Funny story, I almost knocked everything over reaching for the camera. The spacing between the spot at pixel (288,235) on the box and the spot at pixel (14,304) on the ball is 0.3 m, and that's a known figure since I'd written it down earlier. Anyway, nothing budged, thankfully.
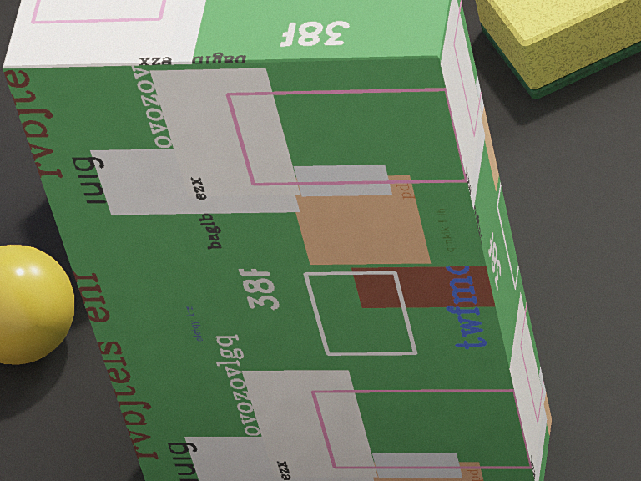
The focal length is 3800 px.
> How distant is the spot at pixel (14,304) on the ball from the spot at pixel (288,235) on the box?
0.3 m
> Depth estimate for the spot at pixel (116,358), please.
2.16 m
